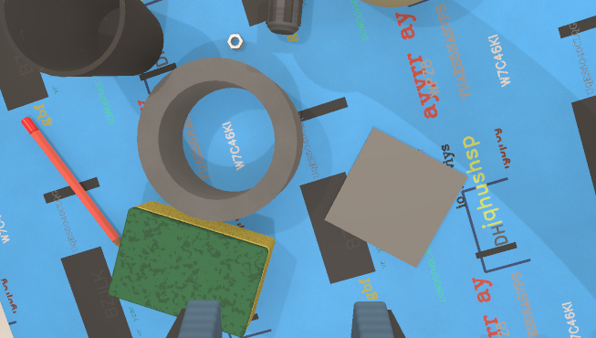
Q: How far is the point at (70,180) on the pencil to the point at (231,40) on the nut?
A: Roughly 15.9 centimetres.
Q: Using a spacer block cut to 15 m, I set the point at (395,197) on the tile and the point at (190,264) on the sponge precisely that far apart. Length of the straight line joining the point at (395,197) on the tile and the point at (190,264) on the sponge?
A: 15 m can't be right. It looks like about 15.1 centimetres.
